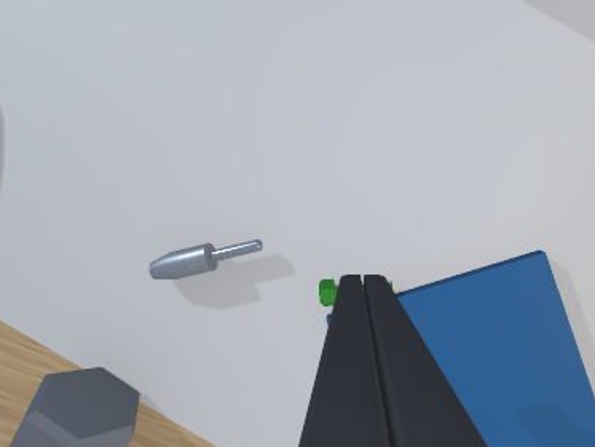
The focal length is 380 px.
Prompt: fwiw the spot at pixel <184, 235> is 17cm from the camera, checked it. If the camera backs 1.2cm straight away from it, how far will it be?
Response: 18.2cm

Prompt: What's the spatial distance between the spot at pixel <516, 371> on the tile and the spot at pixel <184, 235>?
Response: 14.5cm

